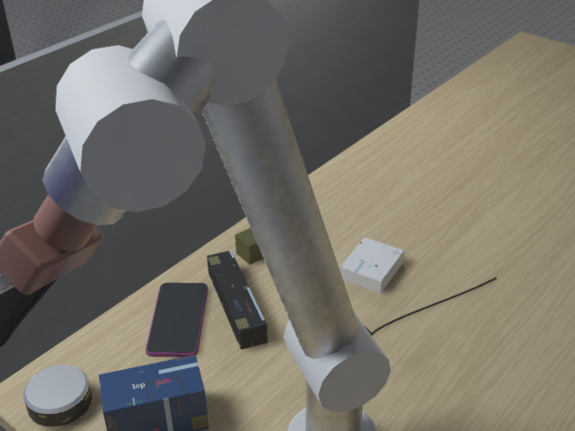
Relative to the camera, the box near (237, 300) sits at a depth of 46.2 inches.
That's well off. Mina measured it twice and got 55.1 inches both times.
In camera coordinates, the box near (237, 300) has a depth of 55.1 inches.
